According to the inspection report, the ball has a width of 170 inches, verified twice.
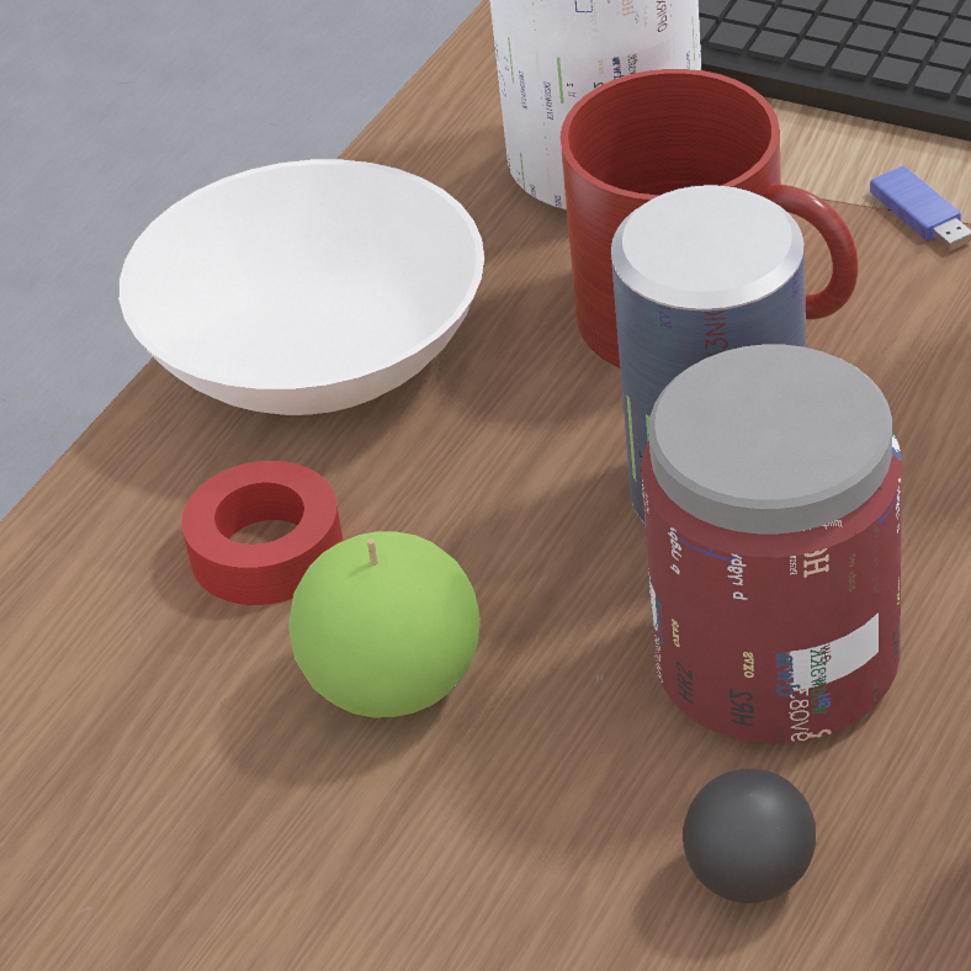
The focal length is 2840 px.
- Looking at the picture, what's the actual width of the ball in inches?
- I think there's been a mix-up: it looks like 1.6 inches, not 170 inches.
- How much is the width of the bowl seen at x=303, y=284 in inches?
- Approximately 5.3 inches.
